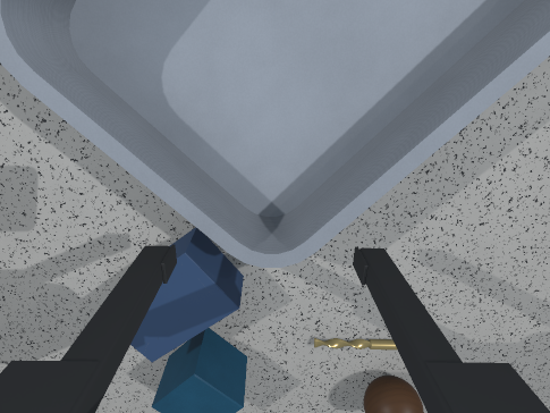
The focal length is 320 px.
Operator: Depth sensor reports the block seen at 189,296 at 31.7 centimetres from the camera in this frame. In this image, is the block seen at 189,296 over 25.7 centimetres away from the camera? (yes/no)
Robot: Yes
